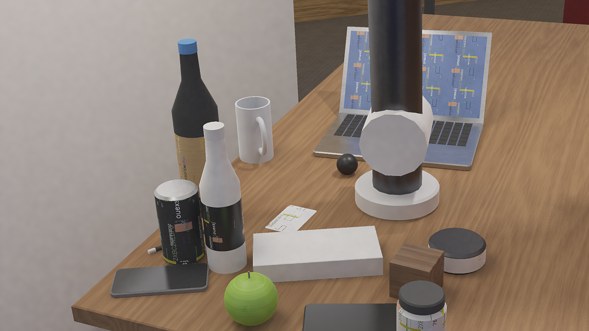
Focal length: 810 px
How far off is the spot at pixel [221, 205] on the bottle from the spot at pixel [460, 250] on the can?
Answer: 354 mm
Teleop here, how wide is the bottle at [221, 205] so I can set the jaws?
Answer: 59 mm
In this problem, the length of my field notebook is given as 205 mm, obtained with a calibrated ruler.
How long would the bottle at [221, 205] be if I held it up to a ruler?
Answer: 236 mm
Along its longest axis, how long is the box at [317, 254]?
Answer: 190 mm
